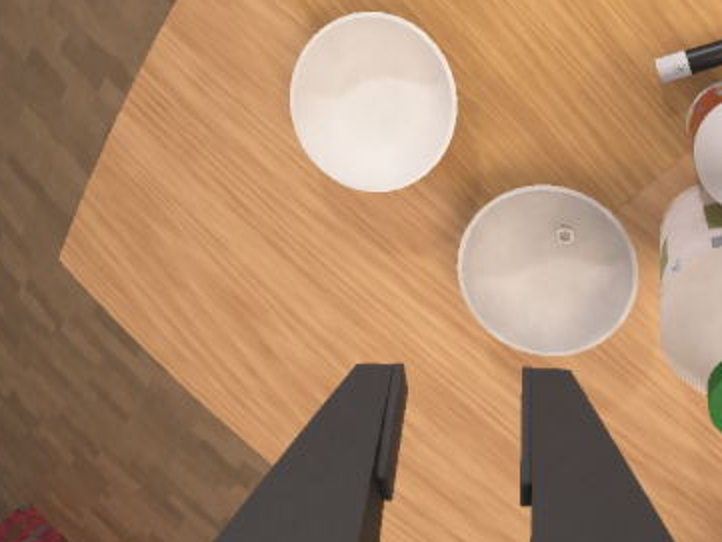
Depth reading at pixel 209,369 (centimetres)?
57.3 centimeters
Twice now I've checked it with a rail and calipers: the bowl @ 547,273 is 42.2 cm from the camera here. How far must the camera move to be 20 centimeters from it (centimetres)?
22.2 centimeters
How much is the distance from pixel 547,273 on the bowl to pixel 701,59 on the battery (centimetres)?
16.2 centimeters
